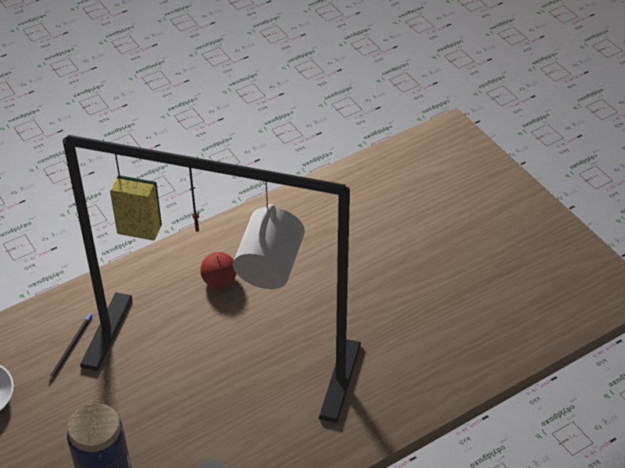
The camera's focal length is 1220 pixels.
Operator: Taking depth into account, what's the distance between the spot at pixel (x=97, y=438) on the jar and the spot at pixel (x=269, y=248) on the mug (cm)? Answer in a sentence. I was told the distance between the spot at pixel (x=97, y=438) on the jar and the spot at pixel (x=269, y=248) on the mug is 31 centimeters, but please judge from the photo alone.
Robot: In the real scene, the spot at pixel (x=97, y=438) on the jar and the spot at pixel (x=269, y=248) on the mug are separated by 36 centimeters, point to point.
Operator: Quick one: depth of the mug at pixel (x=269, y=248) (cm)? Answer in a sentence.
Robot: The depth of the mug at pixel (x=269, y=248) is 173 centimeters.
